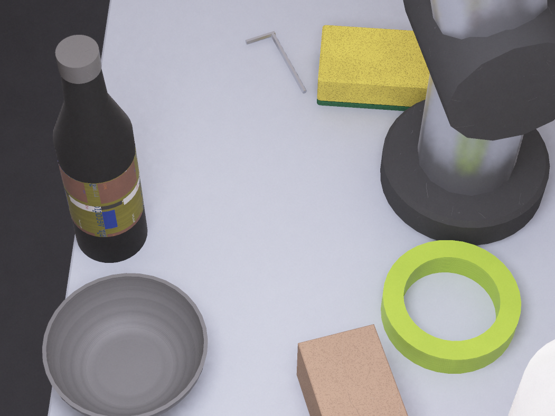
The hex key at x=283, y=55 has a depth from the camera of 1.16 m.
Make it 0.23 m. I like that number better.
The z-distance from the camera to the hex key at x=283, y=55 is 1.16 m.
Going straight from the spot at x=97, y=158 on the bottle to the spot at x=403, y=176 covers 0.27 m.
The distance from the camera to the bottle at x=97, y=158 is 0.92 m.
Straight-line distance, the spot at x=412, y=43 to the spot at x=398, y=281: 0.24 m.
